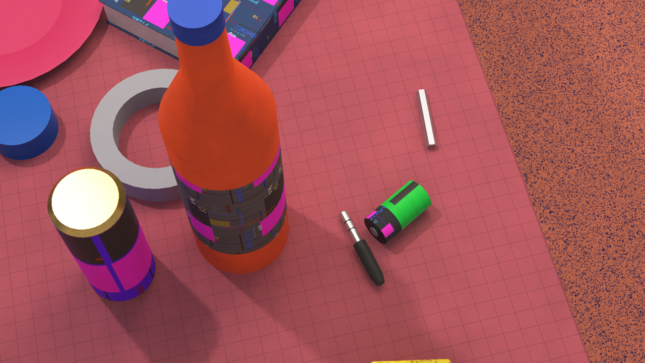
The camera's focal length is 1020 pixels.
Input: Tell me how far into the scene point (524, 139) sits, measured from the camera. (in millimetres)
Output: about 1923 millimeters
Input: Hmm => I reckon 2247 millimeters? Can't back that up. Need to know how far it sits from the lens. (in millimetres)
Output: about 1923 millimeters
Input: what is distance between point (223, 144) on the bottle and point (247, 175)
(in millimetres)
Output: about 40 millimeters
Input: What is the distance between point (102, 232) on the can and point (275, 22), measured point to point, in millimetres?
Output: about 292 millimeters
